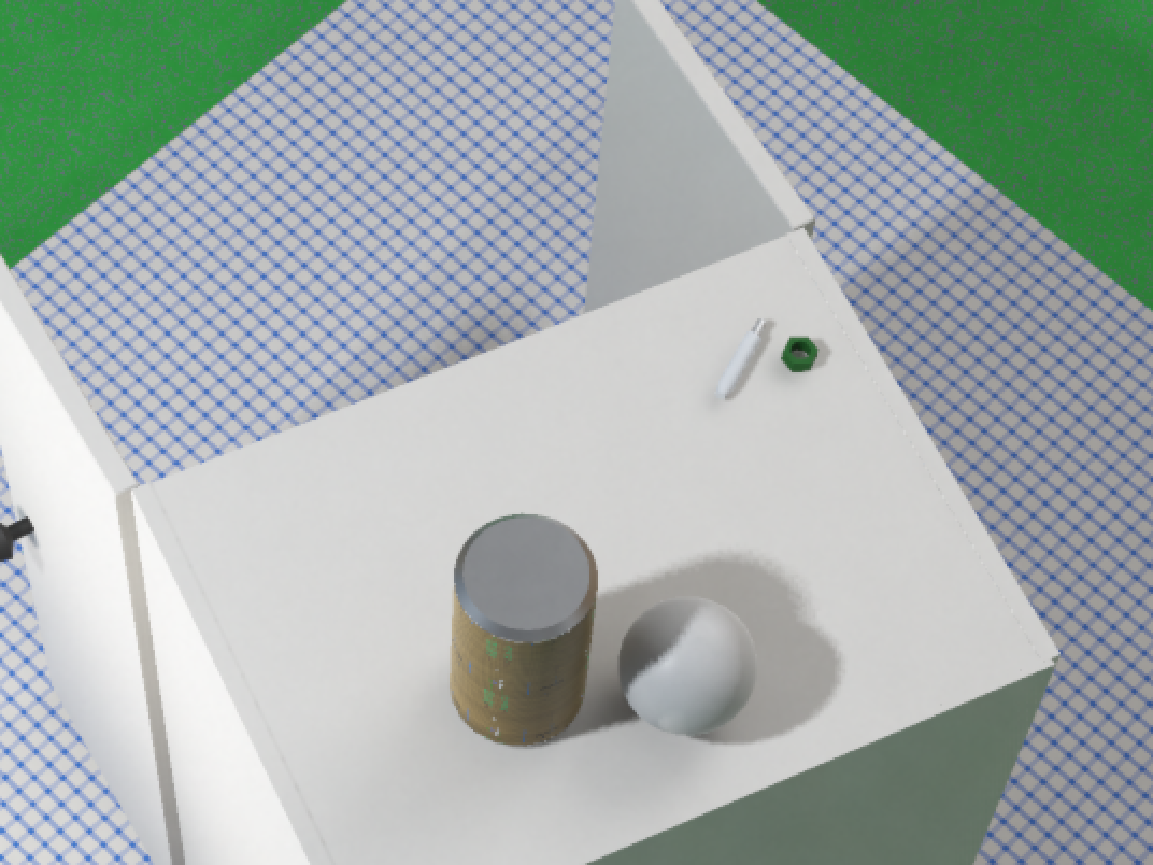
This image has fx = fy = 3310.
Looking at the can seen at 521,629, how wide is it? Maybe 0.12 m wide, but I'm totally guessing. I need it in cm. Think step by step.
Depth ≈ 151.4 cm
Edge pixels: (453, 626), (591, 634)
Size in pixels = √((591 − 453)² + (634 − 626)²) = 138 px
True size = depth × size in pixels / focal length = 151.4 × 138 / 3310 = 6.3 cm
